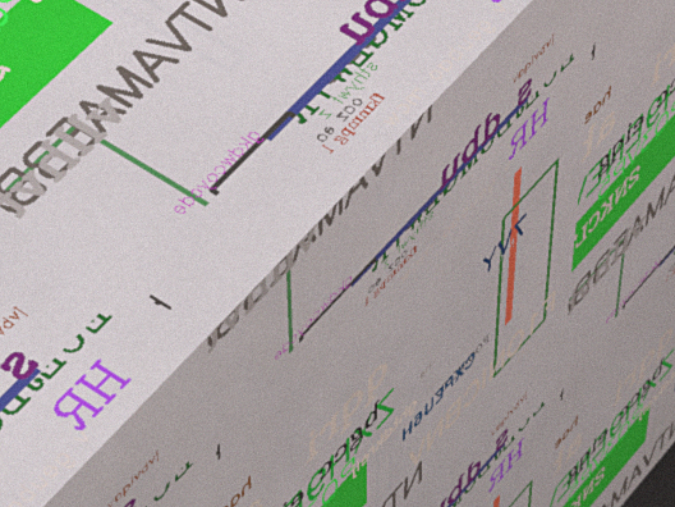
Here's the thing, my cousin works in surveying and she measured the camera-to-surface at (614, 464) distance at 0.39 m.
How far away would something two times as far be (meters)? 0.78 m
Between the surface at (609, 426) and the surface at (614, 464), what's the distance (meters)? 0.012 m
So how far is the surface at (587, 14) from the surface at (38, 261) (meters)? 0.066 m
